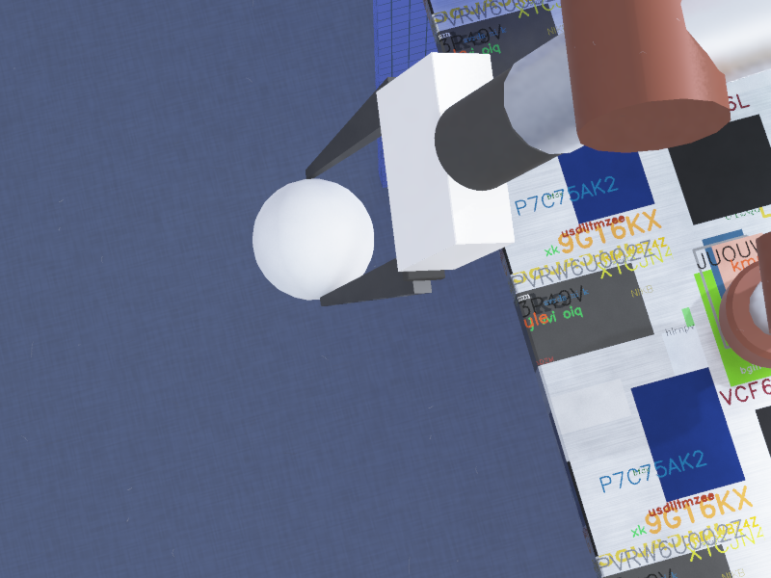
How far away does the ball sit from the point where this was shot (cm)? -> 90.2 centimeters
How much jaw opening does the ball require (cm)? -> 6.5 centimeters
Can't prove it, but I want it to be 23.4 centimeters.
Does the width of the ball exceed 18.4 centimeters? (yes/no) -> no
